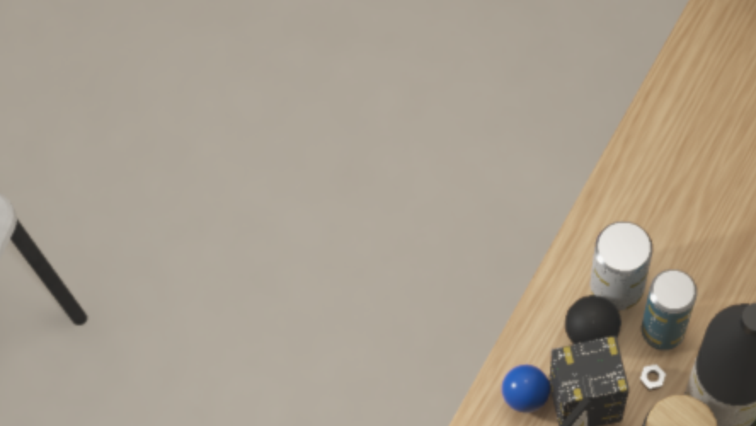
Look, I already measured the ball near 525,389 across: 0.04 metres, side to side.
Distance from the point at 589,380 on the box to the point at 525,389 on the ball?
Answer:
0.08 metres
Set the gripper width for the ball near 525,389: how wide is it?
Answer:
0.04 metres
